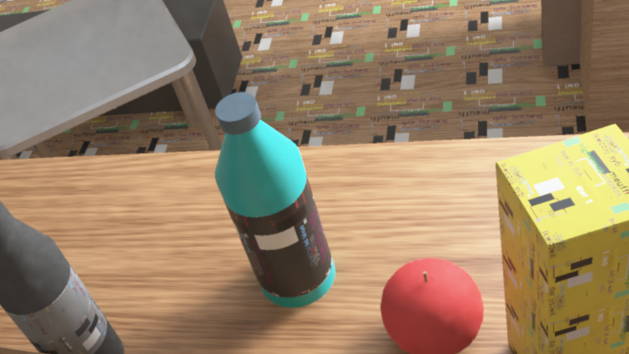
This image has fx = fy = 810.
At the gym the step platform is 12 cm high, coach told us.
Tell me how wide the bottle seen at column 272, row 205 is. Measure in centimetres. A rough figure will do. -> 6 cm
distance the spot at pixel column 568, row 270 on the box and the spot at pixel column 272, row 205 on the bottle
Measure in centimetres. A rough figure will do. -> 22 cm
